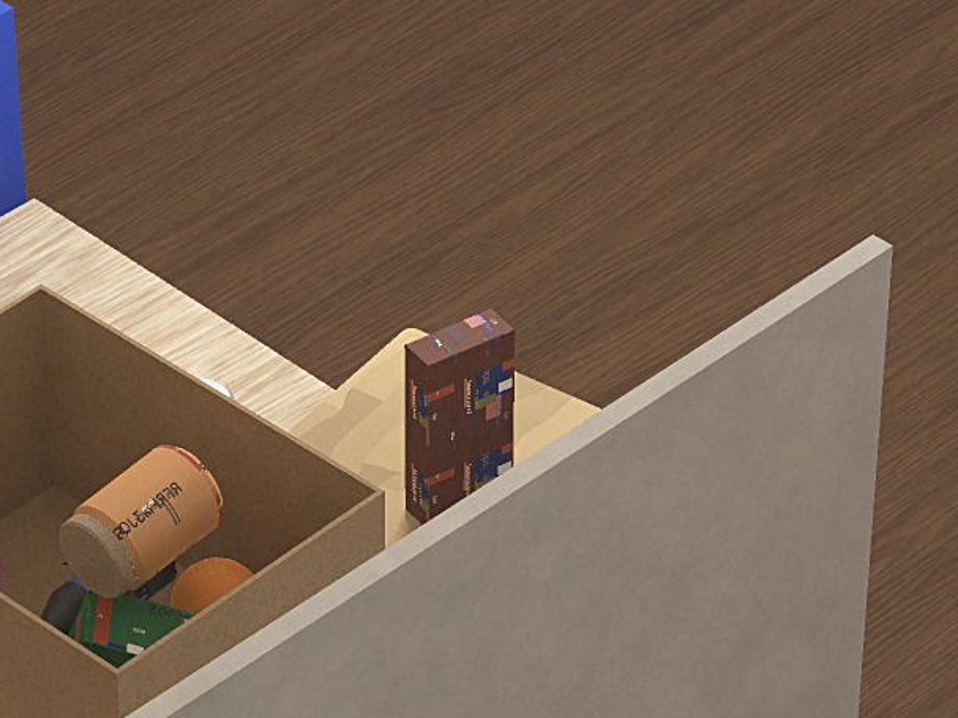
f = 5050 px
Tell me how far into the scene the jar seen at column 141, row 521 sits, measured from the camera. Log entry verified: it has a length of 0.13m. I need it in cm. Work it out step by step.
Actual size = 13.0 cm, as given
Edges: (74, 573), (206, 471)
Size in the image = √((206 - 74)² + (573 - 471)²) = 167 px
Distance from the camera = focal length · actual size / size in the image = 5050 · 13.0 / 167 = 393.1 cm
